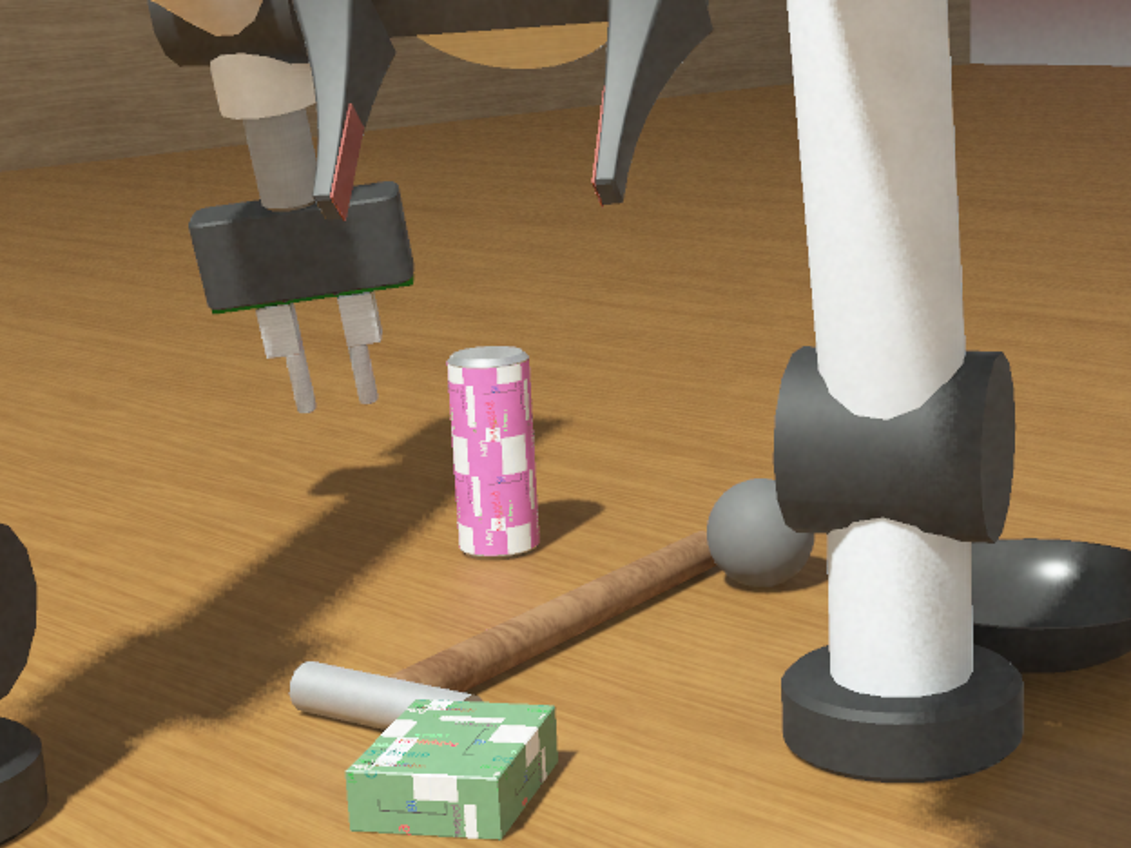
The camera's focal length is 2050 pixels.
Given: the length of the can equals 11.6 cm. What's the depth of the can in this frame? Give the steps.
Actual size ≈ 11.6 cm (as stated)
Endpoints: (487, 346), (499, 558)
Size in the image = √((499 − 487)² + (558 − 346)²) = 212 px
Depth = focal length × actual size / size in the image = 2050 × 11.6 / 212 = 112.2 cm
